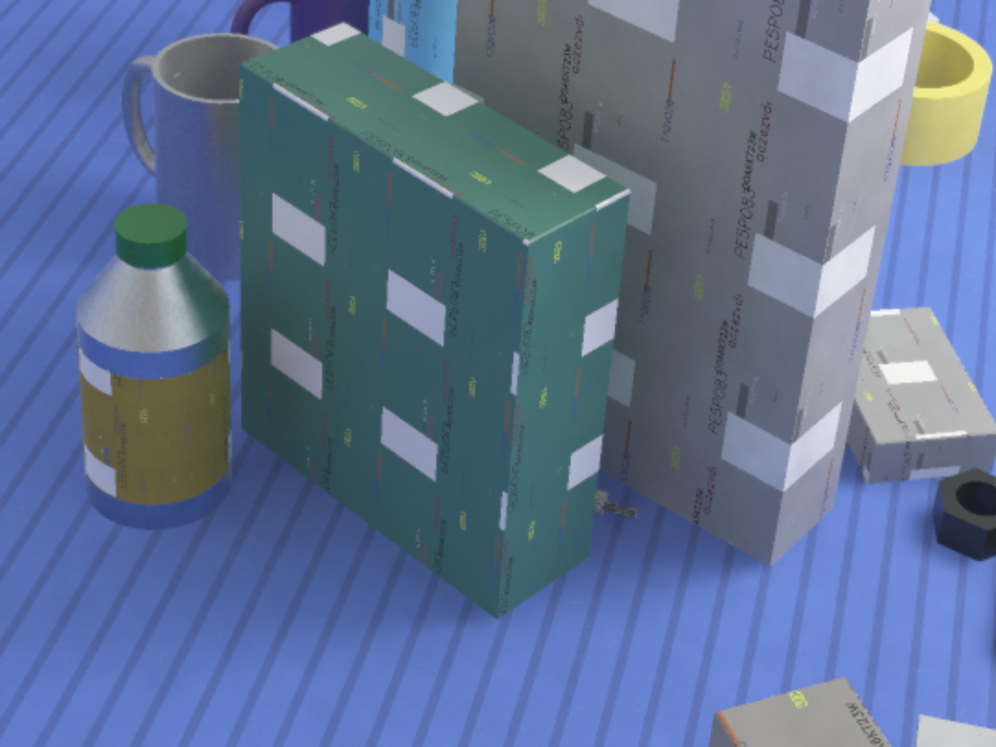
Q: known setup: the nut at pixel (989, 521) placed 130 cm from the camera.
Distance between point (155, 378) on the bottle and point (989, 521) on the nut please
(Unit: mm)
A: around 492 mm
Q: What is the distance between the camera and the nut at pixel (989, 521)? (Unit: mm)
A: 1300 mm
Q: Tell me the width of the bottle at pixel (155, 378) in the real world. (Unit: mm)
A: around 80 mm
